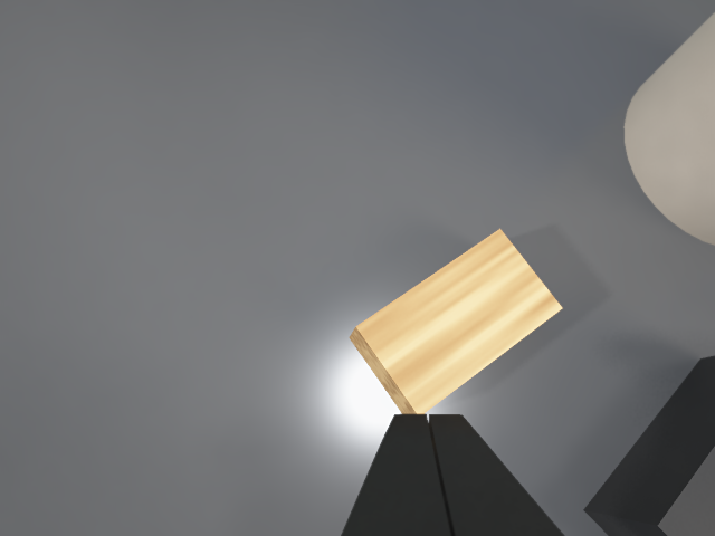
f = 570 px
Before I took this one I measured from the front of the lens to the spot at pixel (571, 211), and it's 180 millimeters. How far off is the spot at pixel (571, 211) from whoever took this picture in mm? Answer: 180 millimeters from the camera.
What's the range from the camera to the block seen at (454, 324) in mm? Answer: It's 148 millimeters away.
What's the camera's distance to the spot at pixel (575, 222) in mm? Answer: 179 millimeters.
